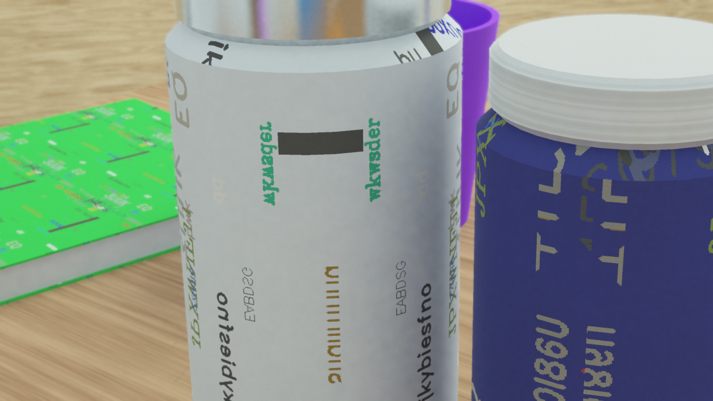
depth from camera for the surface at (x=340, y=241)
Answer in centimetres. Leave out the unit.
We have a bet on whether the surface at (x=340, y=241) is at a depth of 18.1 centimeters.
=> 29.9
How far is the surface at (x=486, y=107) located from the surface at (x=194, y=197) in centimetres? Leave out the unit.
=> 39.5
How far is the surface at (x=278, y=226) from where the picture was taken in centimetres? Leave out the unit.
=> 29.8
